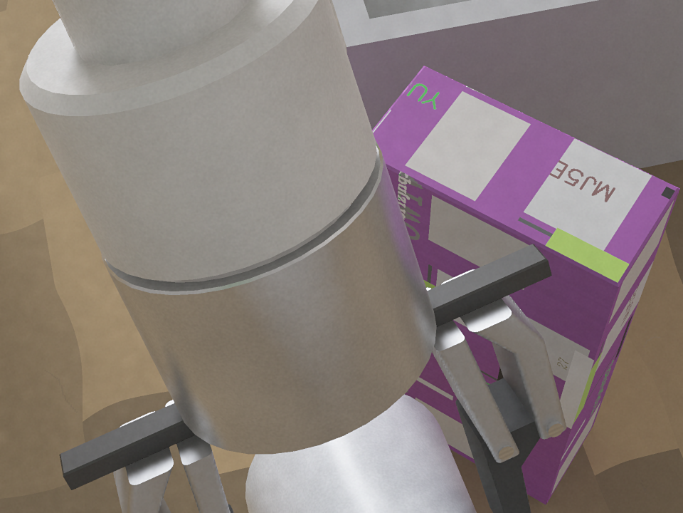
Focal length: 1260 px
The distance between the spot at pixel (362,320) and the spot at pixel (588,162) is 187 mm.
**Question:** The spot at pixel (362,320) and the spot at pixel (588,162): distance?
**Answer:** 187 mm.

